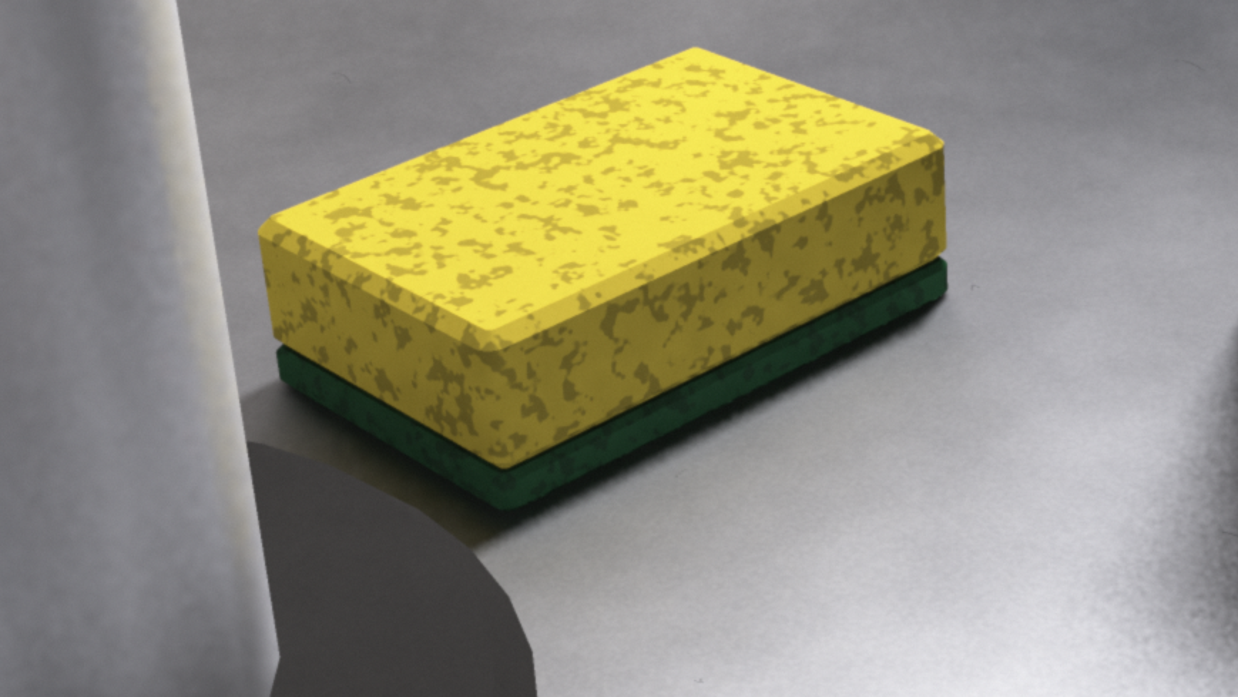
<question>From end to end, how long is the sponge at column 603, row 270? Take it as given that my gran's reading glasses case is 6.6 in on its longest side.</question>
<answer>3.9 in</answer>
